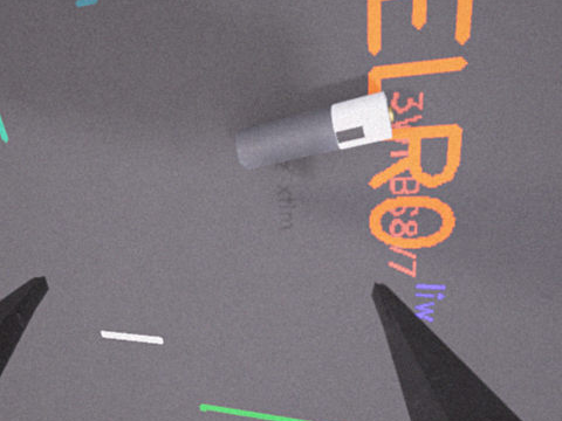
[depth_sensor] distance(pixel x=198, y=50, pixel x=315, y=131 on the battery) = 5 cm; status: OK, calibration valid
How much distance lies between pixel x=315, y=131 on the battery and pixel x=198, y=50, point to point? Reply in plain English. Pixel x=315, y=131 on the battery and pixel x=198, y=50 are 5 cm apart.
